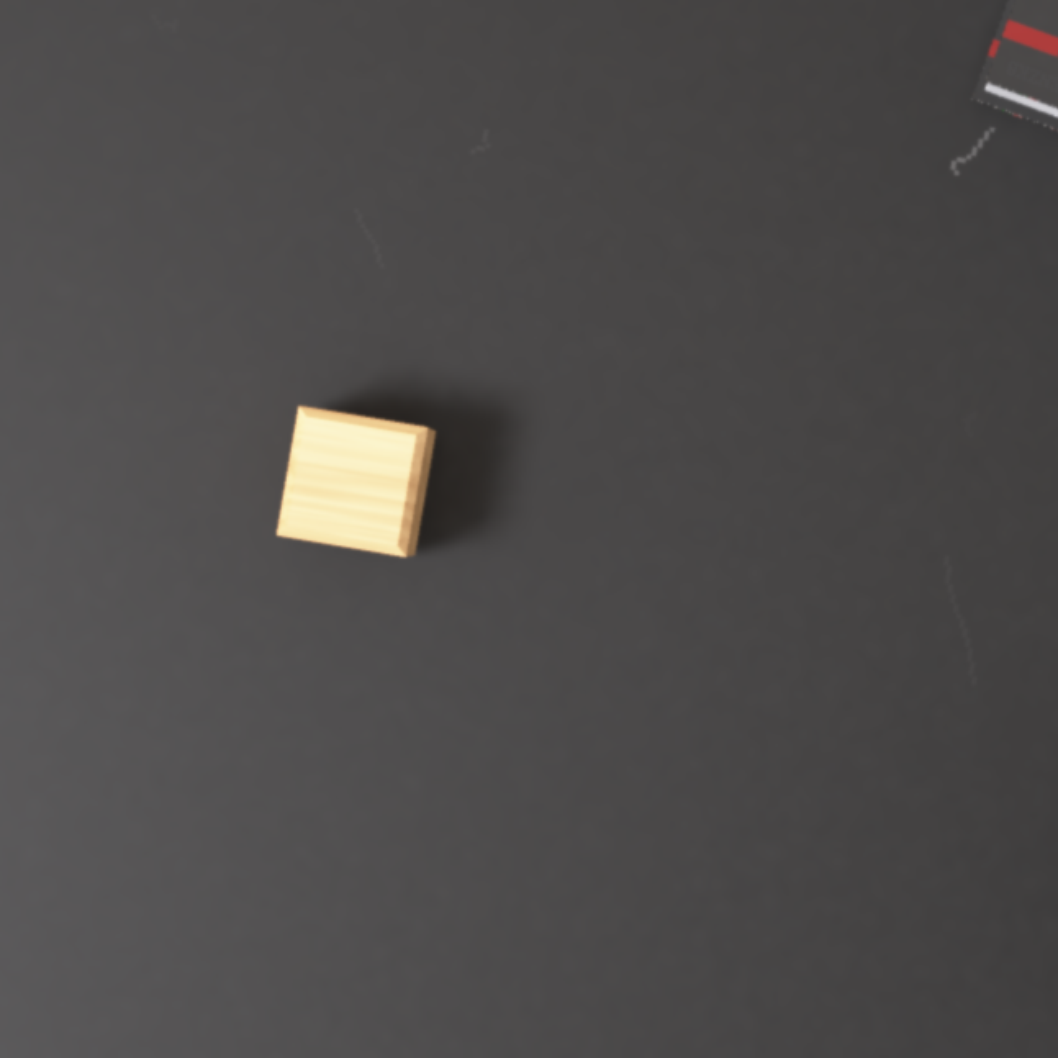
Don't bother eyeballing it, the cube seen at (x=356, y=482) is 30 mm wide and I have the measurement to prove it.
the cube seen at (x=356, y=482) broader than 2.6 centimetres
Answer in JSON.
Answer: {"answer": true}
